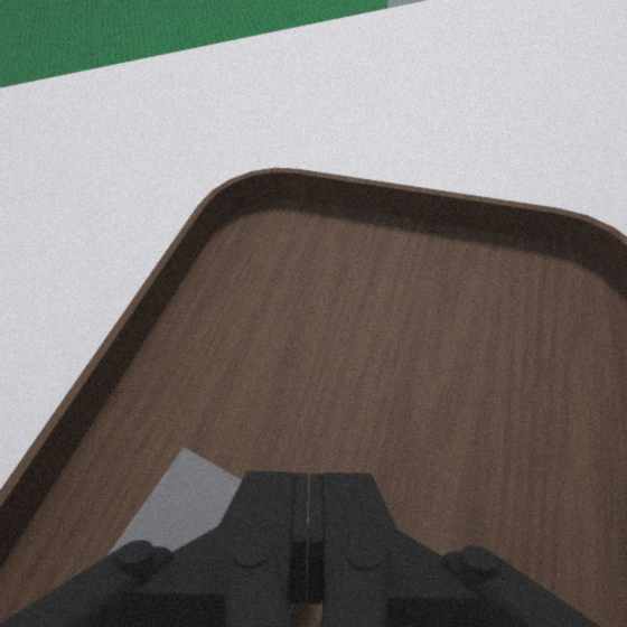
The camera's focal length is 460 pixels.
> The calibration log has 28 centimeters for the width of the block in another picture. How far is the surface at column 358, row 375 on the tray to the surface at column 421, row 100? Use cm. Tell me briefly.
Straight line: 17.7 centimeters.
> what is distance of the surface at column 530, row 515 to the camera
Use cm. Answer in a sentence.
I'd estimate 12.5 centimeters.
